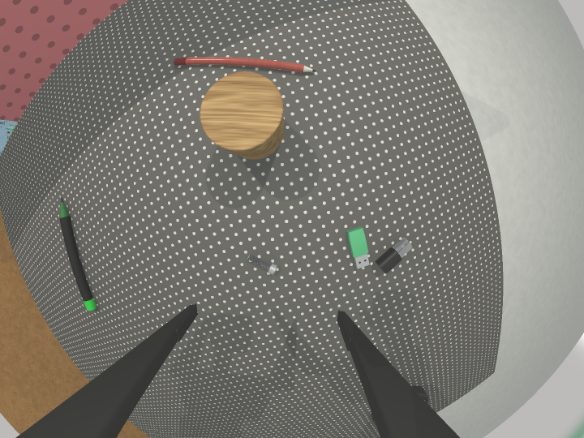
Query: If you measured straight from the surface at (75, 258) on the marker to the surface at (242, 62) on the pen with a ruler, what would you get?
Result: 0.28m
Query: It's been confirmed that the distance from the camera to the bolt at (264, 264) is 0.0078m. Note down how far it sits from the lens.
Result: That 0.0078m doesn't fit this picture. I'd estimate 0.197m.
